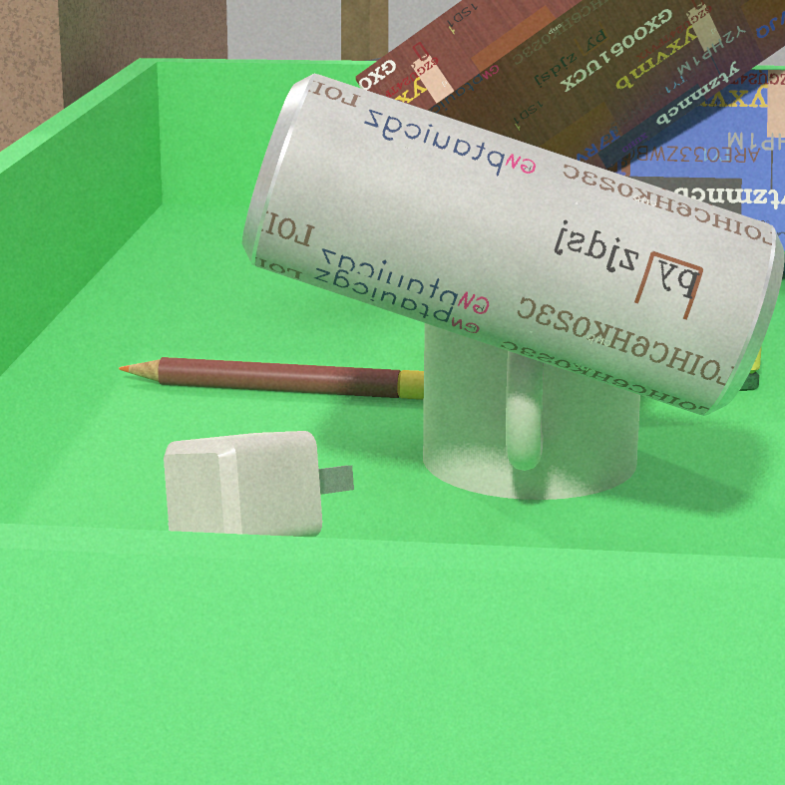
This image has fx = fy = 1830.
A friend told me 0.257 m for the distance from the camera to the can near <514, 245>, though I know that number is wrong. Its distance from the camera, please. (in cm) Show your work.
Actual span ≈ 5.1 cm
Edges: (483, 341), (546, 151)
Apparent span = √((546 - 483)² + (341 - 151)²) = 200 px
Depth = focal length × actual span / apparent span = 1830 × 5.1 / 200 = 46.7 cm
